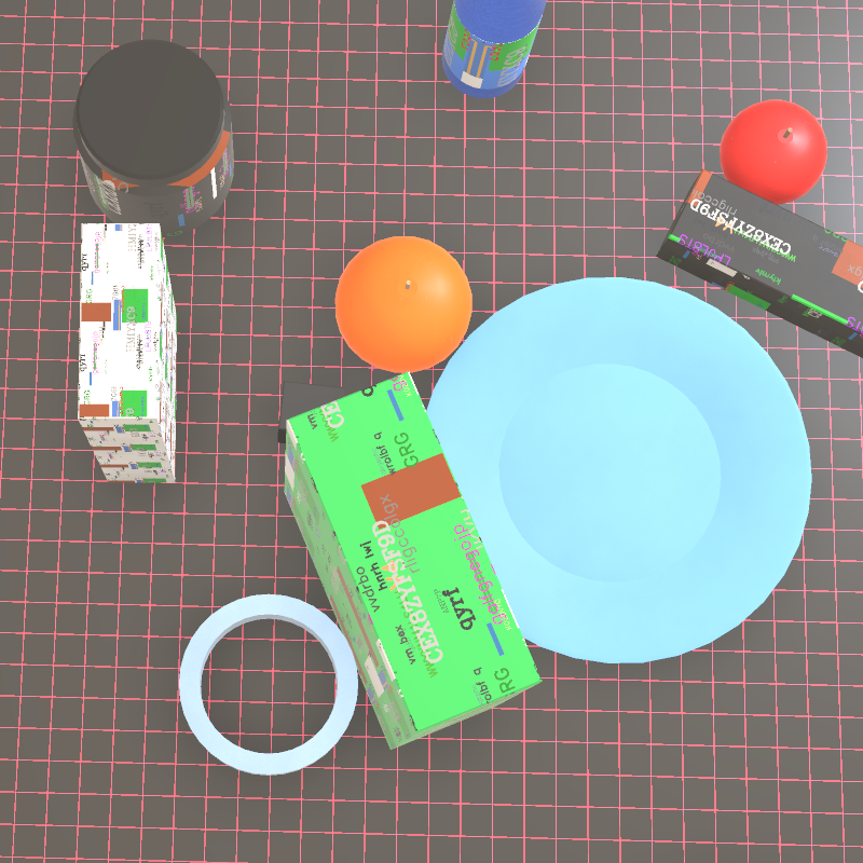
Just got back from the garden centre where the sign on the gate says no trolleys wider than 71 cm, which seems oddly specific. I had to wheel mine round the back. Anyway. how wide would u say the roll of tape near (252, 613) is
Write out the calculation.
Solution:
Distance from the camera ≈ 107.5 cm
Opposite edges: (179, 685), (357, 685)
Apparent size = 357 - 179 = 178 px
Focal length ≈ 1960 px
Physical size = distance from the camera × apparent size / focal length = 107.5 × 178 / 1960 = 9.8 cm
